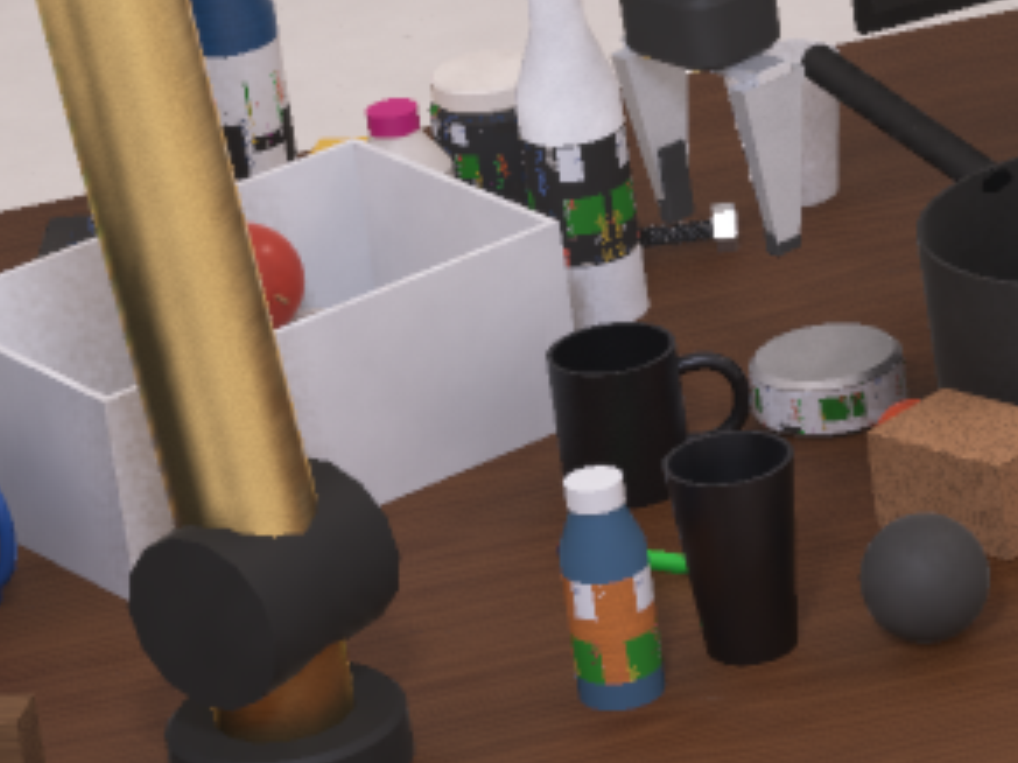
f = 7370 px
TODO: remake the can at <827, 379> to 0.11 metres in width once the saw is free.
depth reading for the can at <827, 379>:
4.01 metres
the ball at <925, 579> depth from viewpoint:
3.73 metres
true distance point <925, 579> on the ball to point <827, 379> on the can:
0.3 metres
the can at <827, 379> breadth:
0.08 metres
